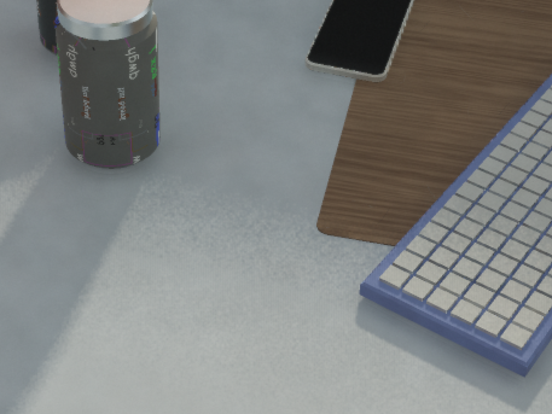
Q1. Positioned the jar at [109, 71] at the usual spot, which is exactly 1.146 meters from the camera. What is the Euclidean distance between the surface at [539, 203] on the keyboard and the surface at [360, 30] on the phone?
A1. 0.336 meters

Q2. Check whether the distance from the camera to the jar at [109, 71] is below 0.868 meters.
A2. No

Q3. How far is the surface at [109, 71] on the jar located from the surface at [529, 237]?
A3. It comes to 0.413 meters.

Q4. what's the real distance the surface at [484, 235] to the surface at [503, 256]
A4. I get 0.029 meters.

